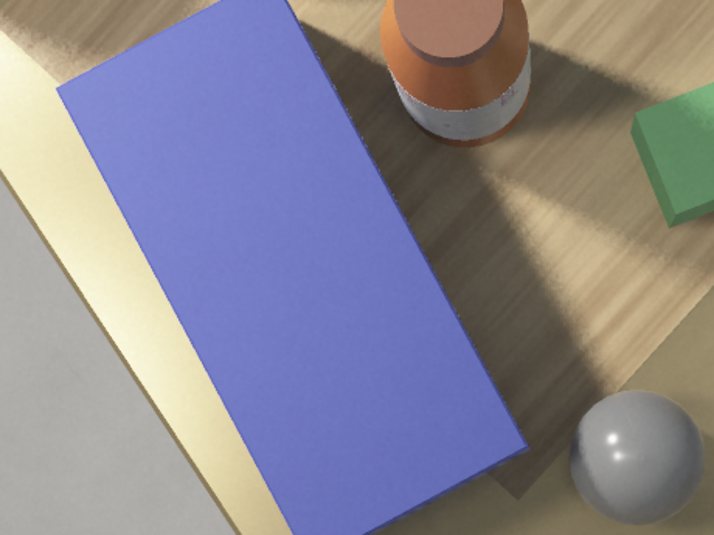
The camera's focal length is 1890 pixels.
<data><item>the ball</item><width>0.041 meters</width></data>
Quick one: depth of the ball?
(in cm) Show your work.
Real span: about 4.1 cm (from the question)
Edges: (590, 504), (685, 410)
Apparent span = sqrt((685 - 590)^2 + (504 - 410)^2) = 134 px
Distance = focal length * real span / apparent span = 1890 * 4.1 / 134 = 57.8 cm
